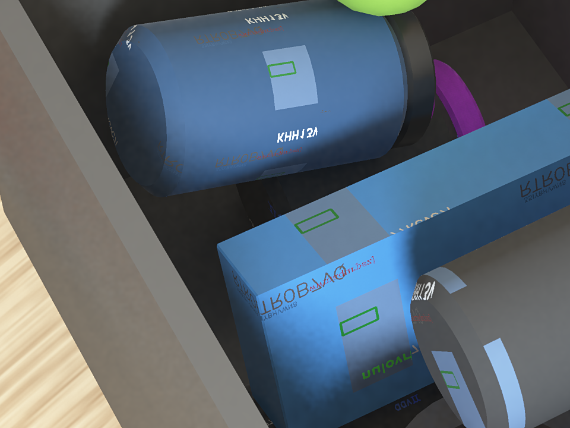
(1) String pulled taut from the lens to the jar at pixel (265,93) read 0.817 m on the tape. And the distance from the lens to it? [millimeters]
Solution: 817 millimeters
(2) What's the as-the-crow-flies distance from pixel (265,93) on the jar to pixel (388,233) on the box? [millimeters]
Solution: 77 millimeters
